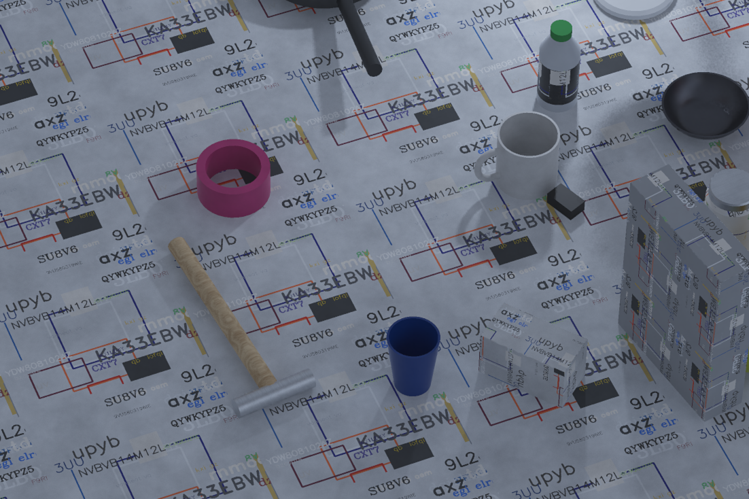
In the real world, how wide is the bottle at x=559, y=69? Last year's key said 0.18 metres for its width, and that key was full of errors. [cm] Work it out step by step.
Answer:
Depth: about 527.2 cm
Edges: (538, 64), (579, 67)
Span in pixels = sqrt((579 - 538)^2 + (67 - 64)^2) = 41 px
Focal length: about 3840 px
Real span = depth * span in pixels / focal length = 527.2 * 41 / 3840 = 5.6 cm
